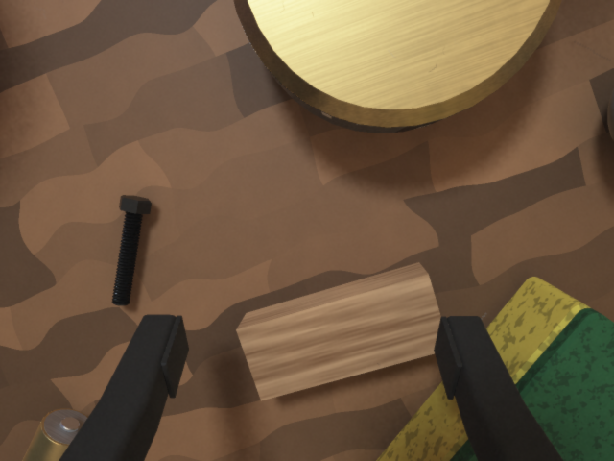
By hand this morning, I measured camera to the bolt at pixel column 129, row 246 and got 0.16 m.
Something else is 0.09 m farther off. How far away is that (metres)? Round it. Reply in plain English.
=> Going by the figure you gave, it's 0.25 m.
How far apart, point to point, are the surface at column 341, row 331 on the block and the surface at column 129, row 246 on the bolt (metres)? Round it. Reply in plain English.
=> Straight-line distance, the surface at column 341, row 331 on the block to the surface at column 129, row 246 on the bolt: 0.08 m.
